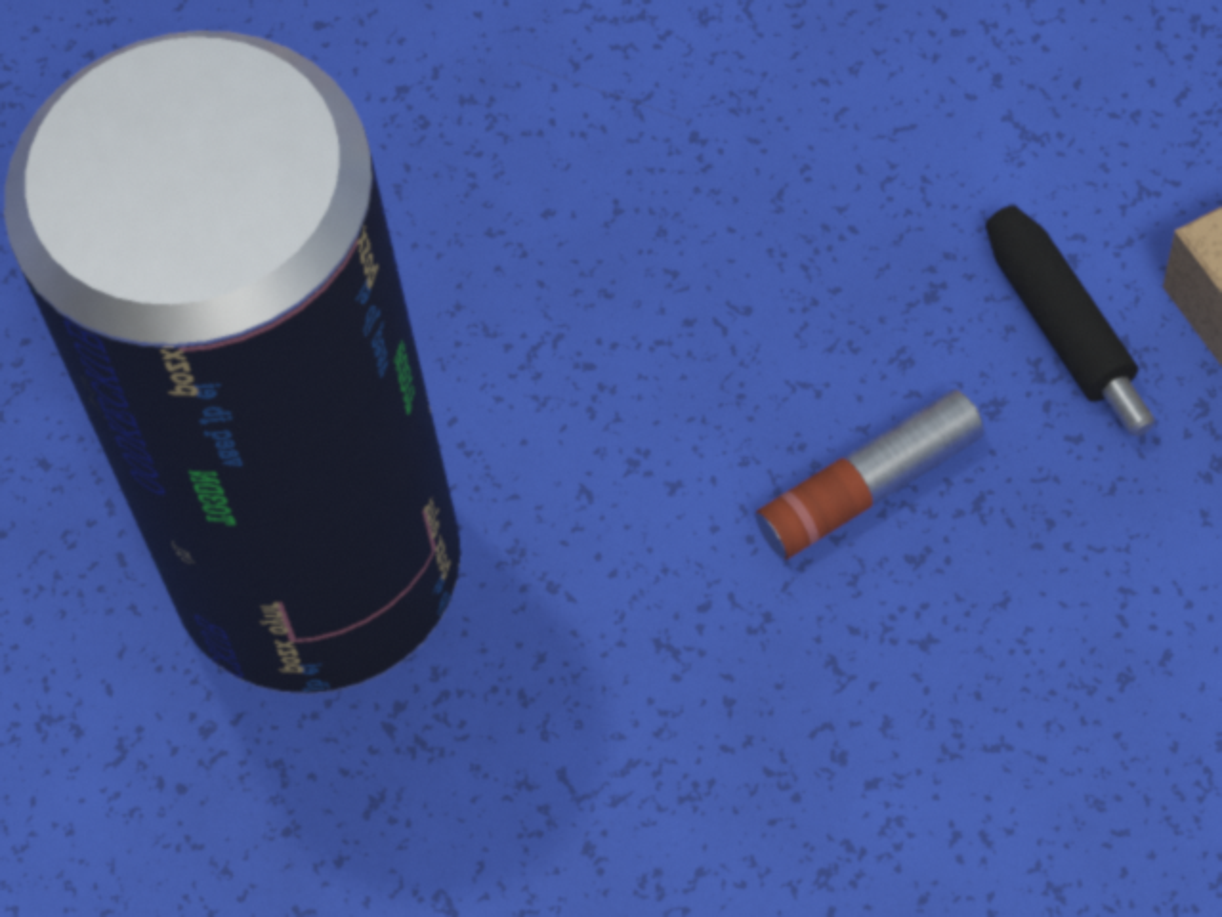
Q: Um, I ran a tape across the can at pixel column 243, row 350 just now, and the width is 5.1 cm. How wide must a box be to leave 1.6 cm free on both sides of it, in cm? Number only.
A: 8.3
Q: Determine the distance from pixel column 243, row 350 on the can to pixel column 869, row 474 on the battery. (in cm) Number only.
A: 15
